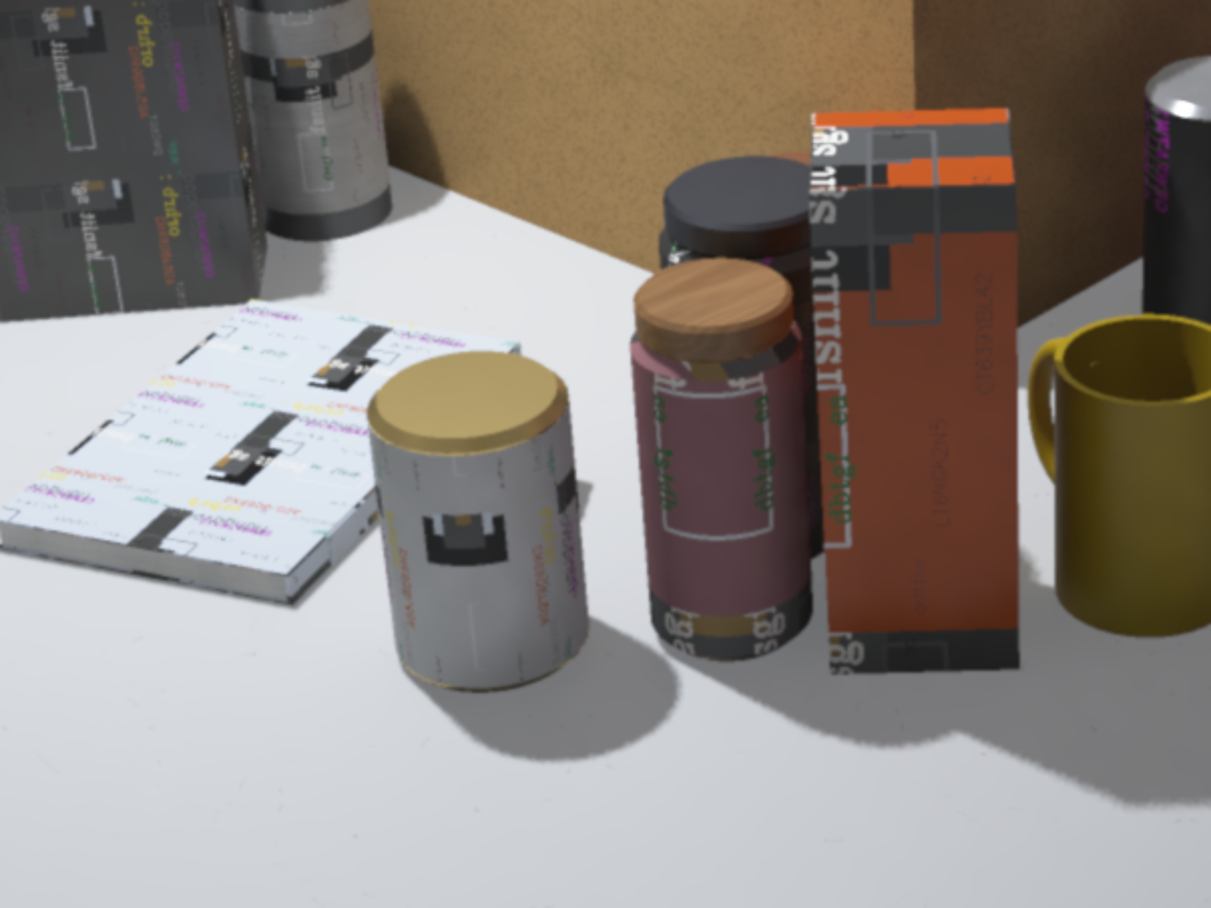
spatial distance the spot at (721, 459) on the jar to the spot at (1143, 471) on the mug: 0.16 m
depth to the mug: 1.09 m
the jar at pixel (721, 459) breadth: 0.06 m
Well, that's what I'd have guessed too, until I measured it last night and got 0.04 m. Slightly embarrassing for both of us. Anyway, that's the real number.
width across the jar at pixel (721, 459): 0.04 m
